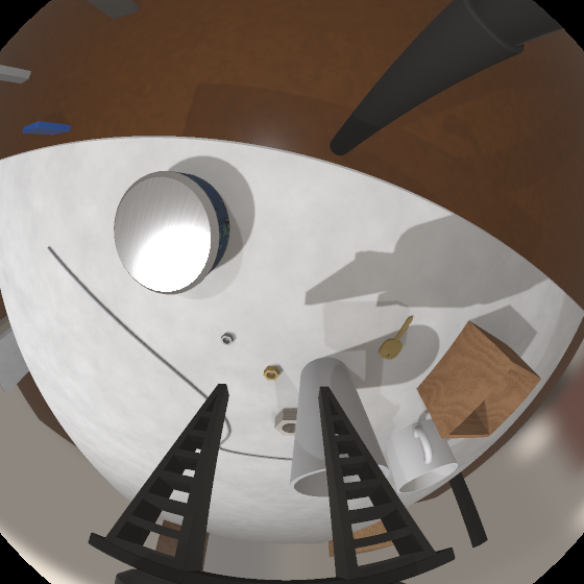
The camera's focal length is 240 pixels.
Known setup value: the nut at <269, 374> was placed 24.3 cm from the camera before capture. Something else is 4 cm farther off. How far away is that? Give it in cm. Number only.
28.3
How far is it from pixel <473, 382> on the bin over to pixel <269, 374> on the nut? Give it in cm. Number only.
22.3
